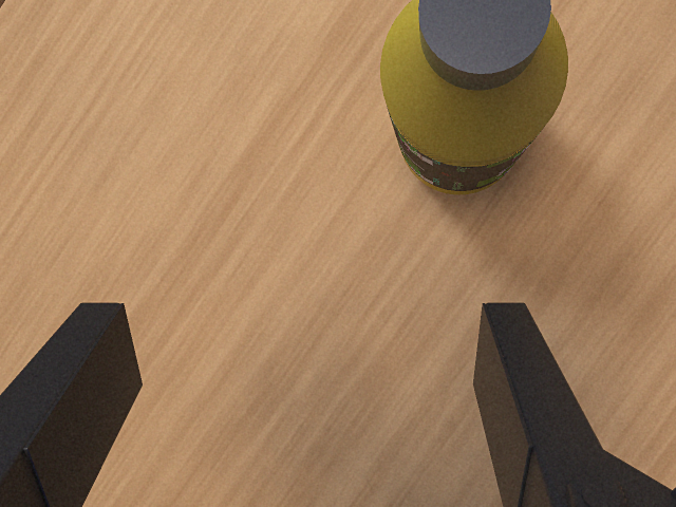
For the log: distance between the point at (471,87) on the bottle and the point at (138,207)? 195 millimetres
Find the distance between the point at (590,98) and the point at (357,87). 105 millimetres
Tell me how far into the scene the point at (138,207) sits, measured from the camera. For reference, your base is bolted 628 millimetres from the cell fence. 287 millimetres
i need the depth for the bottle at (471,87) 142 millimetres
